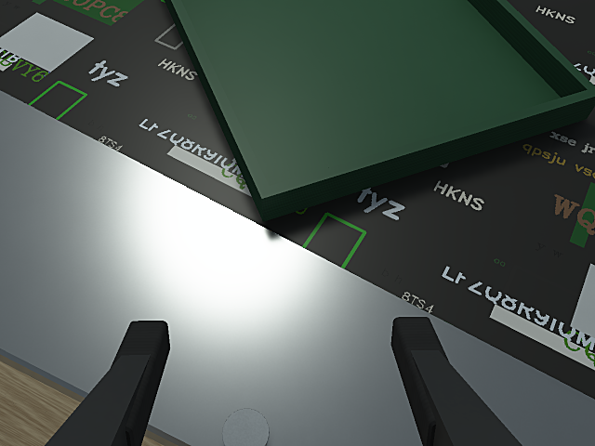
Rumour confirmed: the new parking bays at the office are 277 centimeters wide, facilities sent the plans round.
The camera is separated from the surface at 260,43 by 36.4 centimeters.
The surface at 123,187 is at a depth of 29.7 centimeters.
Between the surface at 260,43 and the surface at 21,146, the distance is 16.4 centimeters.
